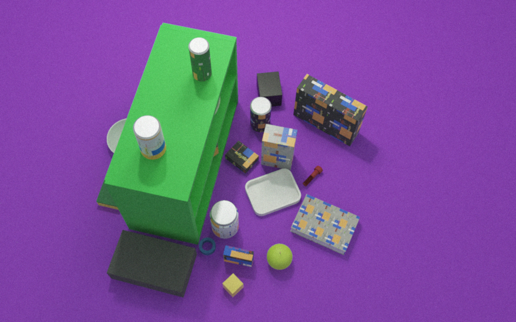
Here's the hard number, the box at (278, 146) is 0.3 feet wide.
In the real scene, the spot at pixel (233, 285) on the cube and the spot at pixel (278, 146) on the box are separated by 1.3 feet, point to point.
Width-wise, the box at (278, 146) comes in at 0.3 feet.
